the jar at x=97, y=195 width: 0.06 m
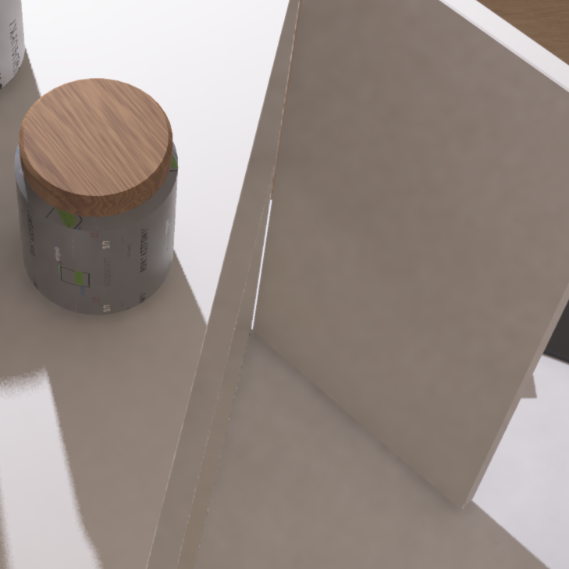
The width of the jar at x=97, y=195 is 0.06 m.
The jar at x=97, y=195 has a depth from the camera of 0.576 m.
